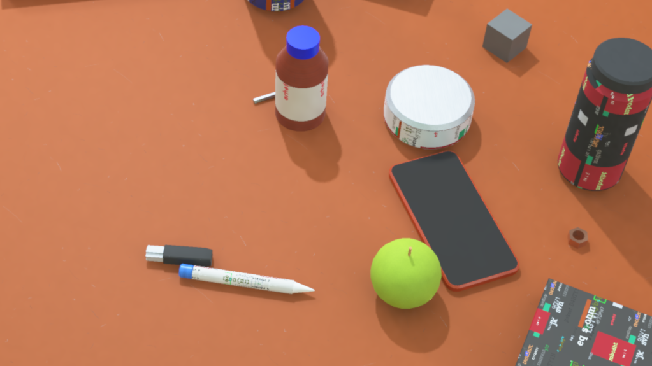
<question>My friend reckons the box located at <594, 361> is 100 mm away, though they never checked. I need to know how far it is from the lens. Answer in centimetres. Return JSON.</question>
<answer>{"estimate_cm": 92.4}</answer>
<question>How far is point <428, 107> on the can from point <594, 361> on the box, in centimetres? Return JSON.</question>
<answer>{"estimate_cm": 29.1}</answer>
